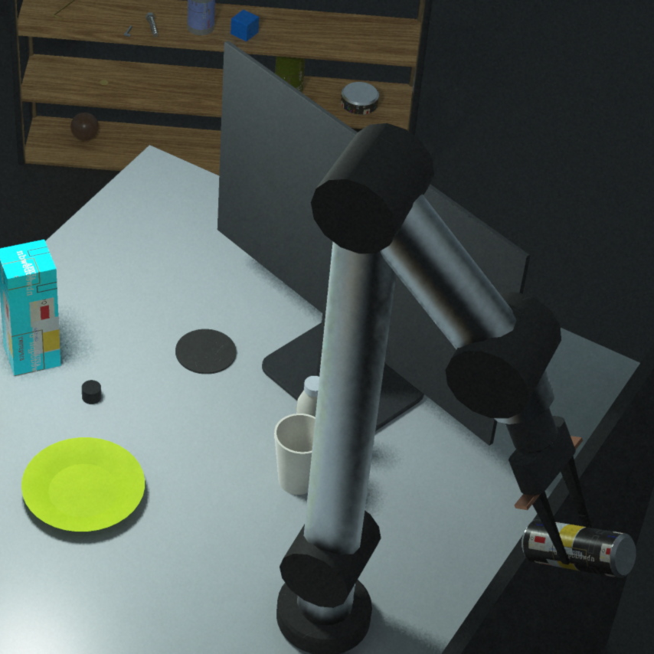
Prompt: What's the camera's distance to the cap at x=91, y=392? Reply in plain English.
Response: Somewhere near 2.86 m.

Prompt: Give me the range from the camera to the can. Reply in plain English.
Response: It's roughly 2.23 m from the lens.

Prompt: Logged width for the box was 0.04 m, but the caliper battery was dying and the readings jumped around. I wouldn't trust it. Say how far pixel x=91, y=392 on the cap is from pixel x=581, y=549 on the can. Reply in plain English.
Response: Straight line: 0.91 m.

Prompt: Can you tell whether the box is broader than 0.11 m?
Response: nope

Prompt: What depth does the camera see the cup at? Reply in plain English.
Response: About 2.68 m from the camera.

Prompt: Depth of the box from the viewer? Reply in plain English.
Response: Roughly 2.81 m.

